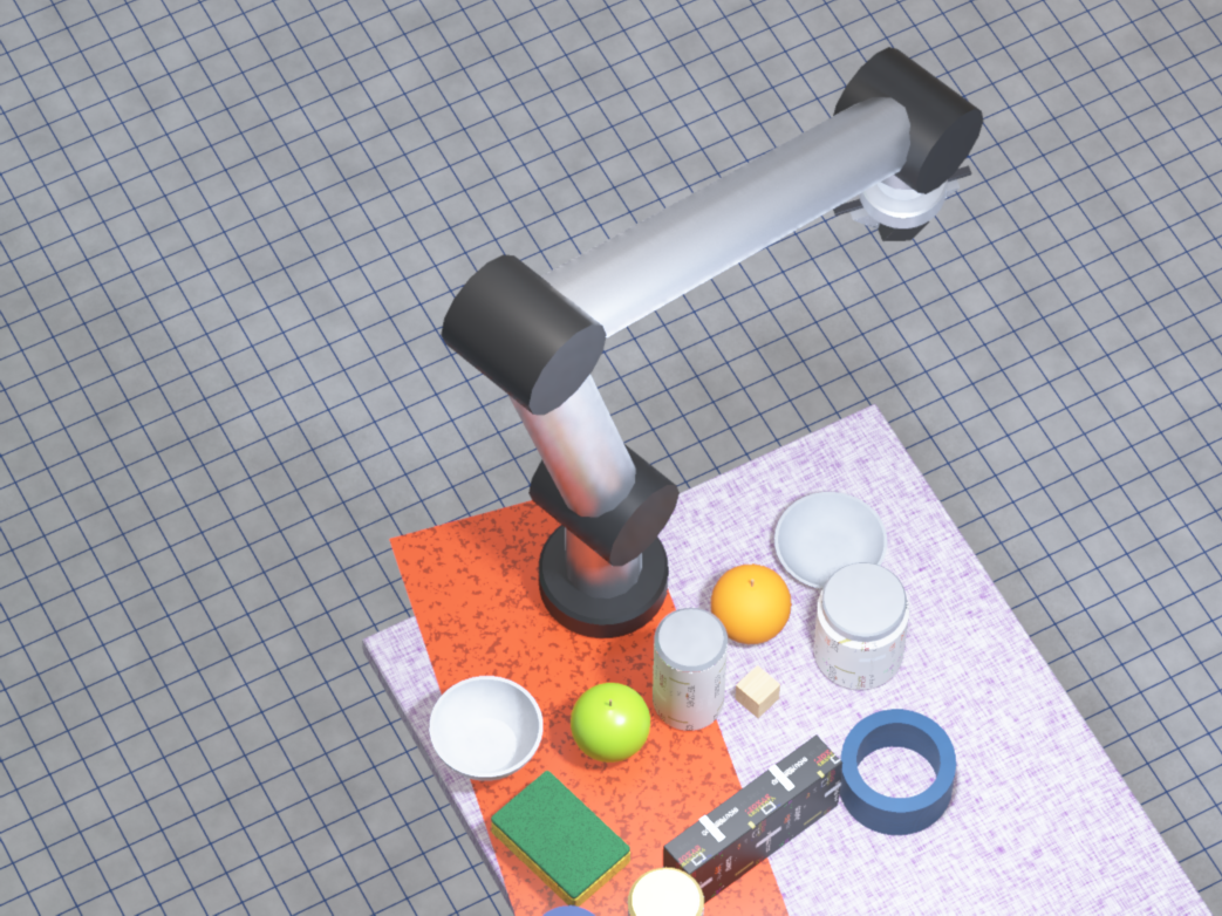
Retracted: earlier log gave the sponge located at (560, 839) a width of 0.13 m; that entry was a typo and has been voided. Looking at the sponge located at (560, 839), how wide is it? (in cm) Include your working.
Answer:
Depth ≈ 406.3 cm
Edge pixels: (532, 869), (590, 808)
Size in the image = √((590 − 532)² + (869 − 808)²) = 84 px
Focal length ≈ 4530 px
True size = depth × size in the image ÷ focal length = 406.3 × 84 ÷ 4530 = 7.5 cm
